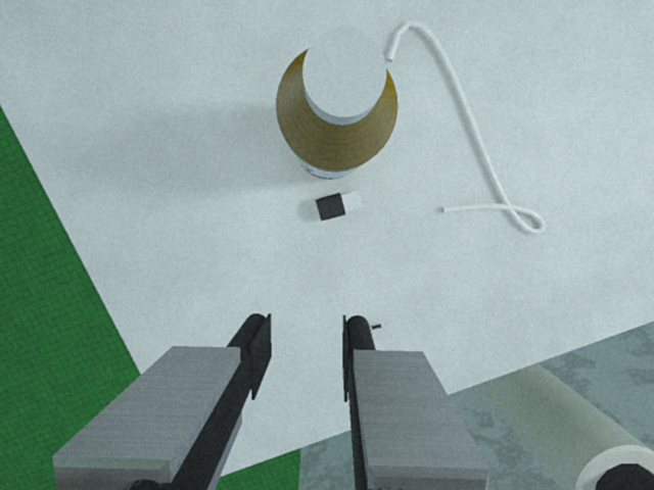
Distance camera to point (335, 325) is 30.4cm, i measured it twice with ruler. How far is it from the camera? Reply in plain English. Depth: 30.4cm.
